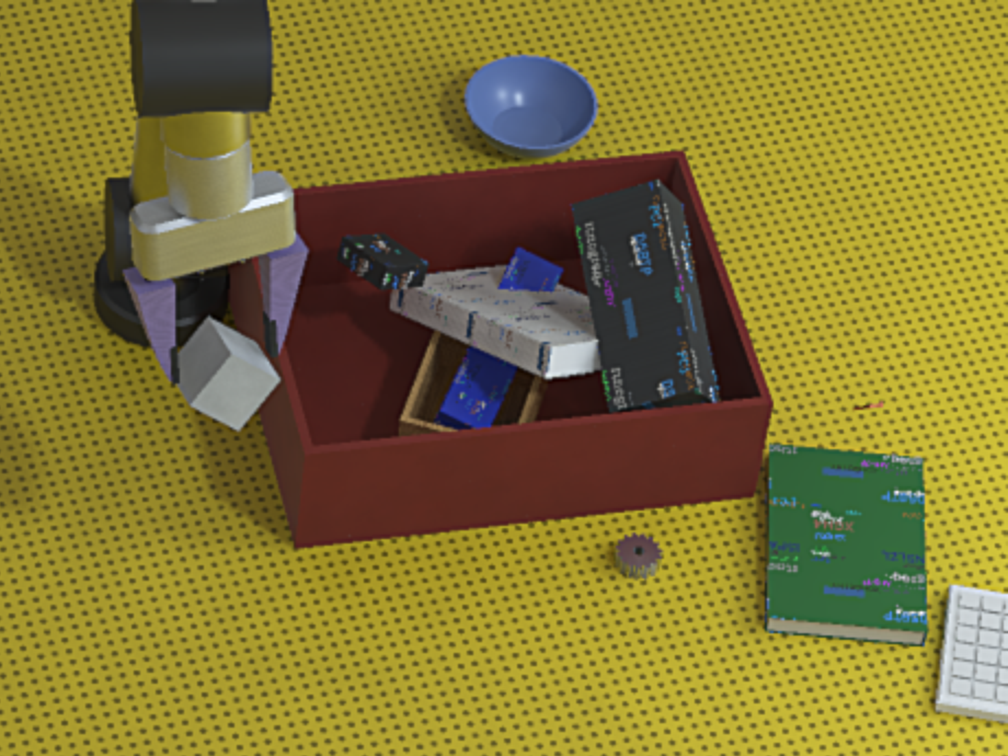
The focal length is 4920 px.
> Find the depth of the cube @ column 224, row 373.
3.84 metres.
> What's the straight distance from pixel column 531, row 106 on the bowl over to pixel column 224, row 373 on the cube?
0.74 metres.
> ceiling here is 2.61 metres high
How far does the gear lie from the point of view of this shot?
4.12 metres.
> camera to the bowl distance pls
4.48 metres.
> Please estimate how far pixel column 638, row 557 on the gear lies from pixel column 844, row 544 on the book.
0.18 metres.
